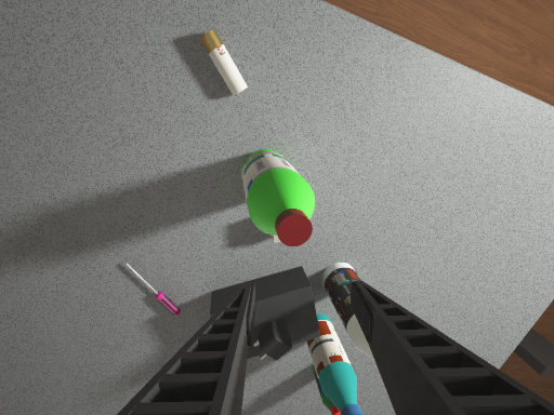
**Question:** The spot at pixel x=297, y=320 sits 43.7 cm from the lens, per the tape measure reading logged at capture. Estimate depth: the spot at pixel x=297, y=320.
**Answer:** 43.7 cm

